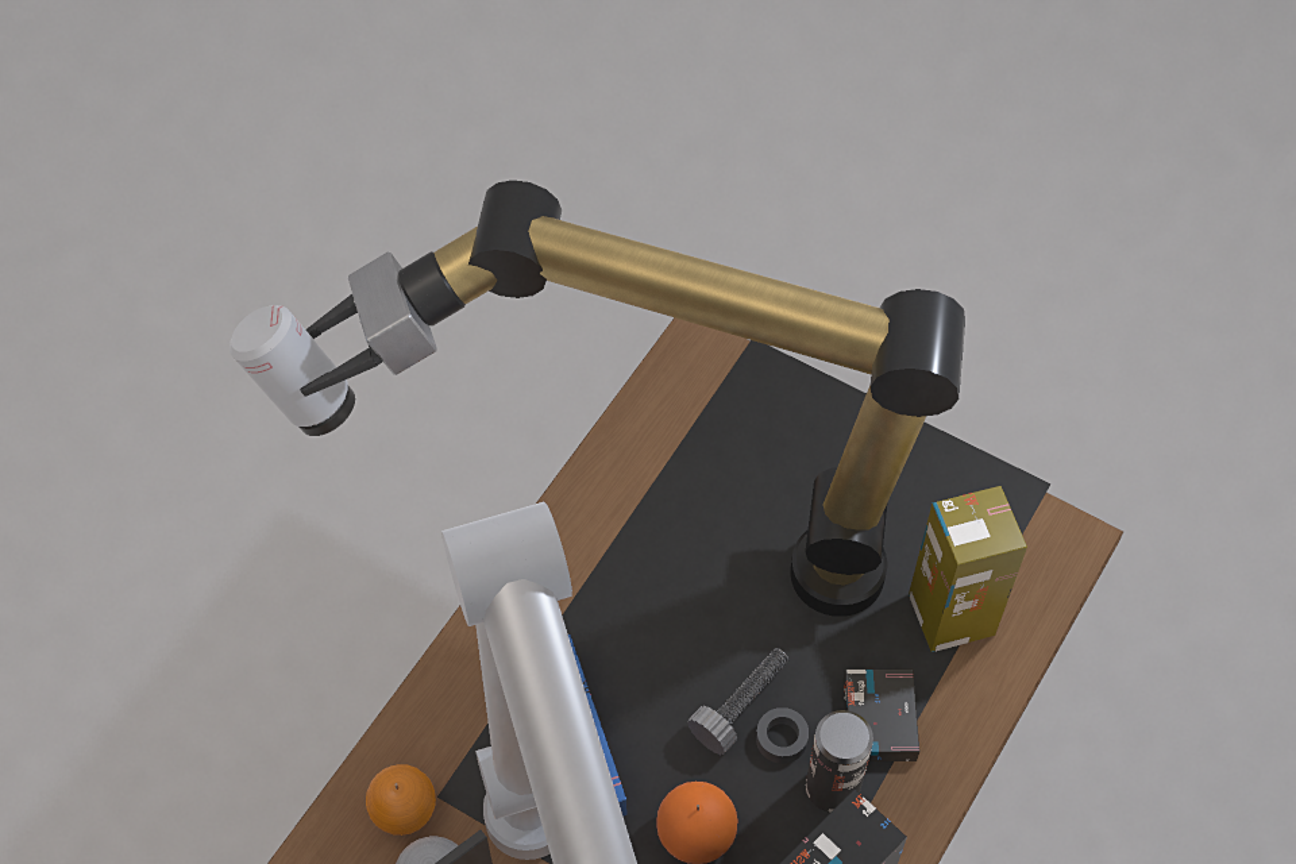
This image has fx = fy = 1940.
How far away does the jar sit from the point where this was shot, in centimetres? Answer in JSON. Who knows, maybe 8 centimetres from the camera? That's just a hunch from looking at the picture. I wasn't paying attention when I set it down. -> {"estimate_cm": 178}
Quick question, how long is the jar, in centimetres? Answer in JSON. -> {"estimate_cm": 13}
